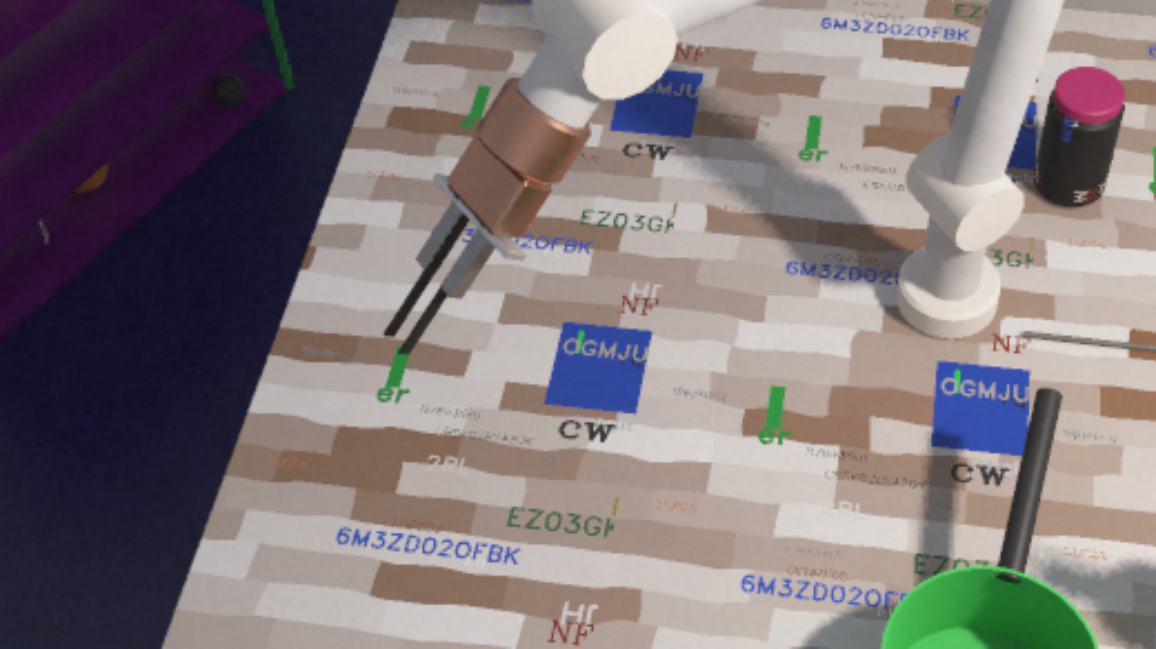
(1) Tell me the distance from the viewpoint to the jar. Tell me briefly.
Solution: 168 cm from the camera.
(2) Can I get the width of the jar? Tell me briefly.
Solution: I'd put it at 7 cm.
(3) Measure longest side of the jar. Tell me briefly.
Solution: My estimate is 14 cm.
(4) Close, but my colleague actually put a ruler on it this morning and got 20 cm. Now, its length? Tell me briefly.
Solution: 20 cm end to end.
